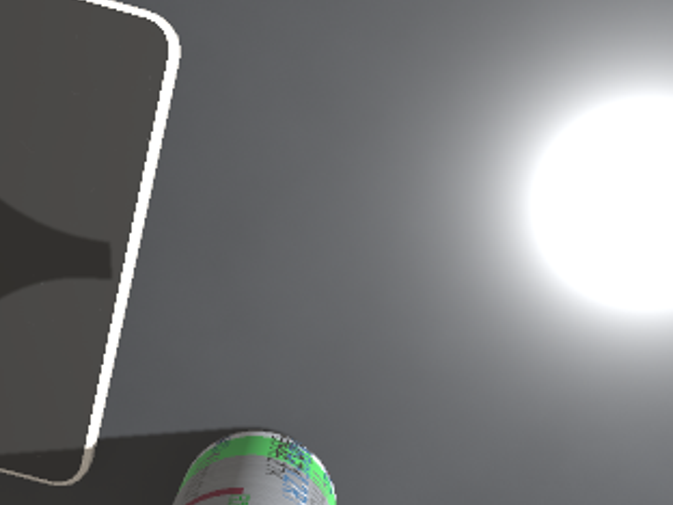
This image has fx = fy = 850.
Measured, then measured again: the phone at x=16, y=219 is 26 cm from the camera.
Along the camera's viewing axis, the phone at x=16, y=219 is 26 cm out.
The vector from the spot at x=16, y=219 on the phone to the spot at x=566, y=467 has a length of 19 cm.
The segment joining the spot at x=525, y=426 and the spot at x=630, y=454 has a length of 4 cm.
